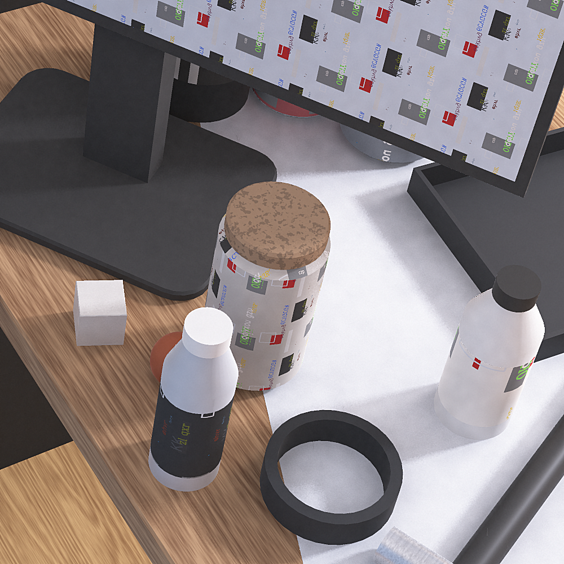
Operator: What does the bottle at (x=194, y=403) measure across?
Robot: 0.047 m.
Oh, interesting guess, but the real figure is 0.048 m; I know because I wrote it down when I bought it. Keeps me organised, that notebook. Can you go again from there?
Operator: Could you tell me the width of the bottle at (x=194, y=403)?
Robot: 0.048 m.
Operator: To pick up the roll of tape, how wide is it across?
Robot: 0.093 m.
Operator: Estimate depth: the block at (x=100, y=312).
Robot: 1.244 m.
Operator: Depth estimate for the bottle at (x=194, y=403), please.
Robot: 1.123 m.
